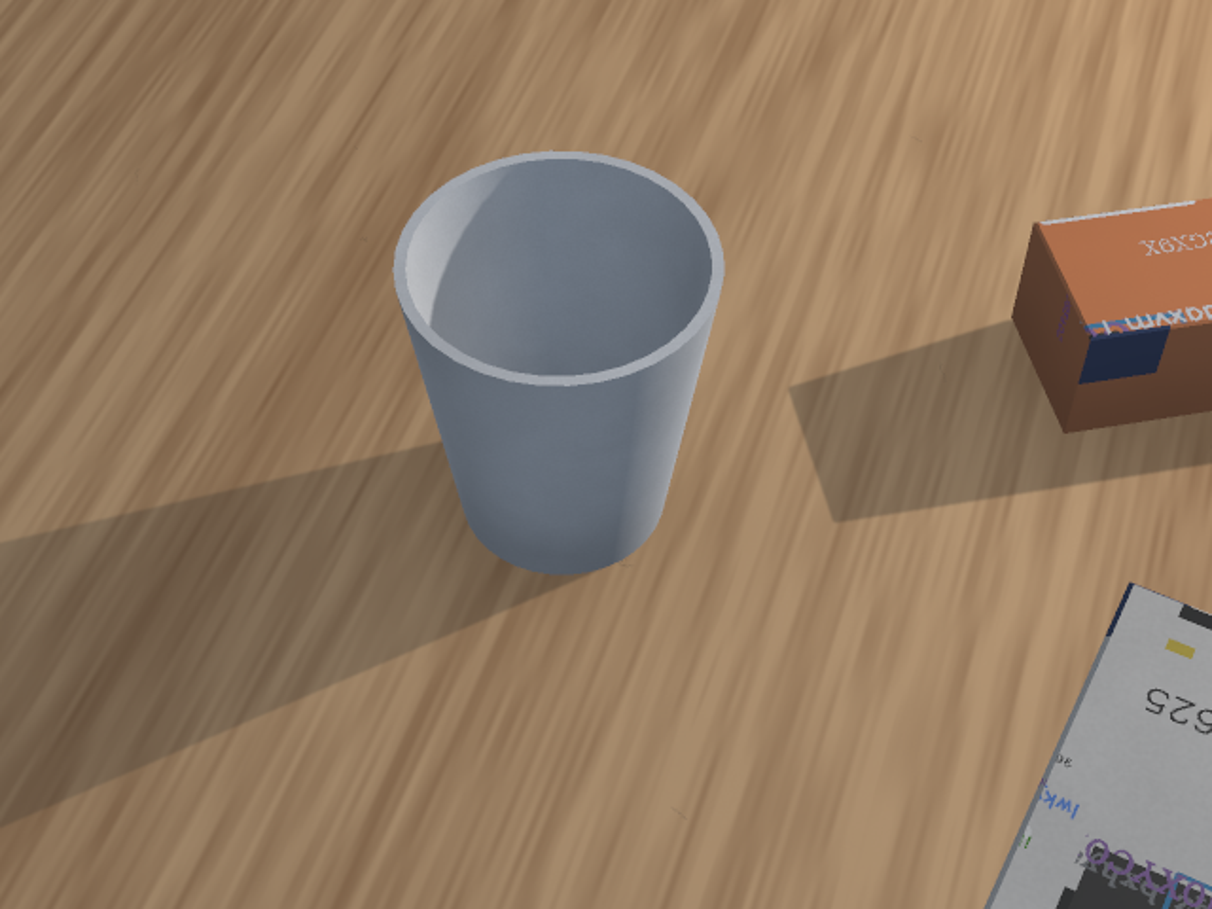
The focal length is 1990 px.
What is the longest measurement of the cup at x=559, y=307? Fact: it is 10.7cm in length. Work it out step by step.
Physical size = 10.7 cm (given)
So the length is 10.7 cm.
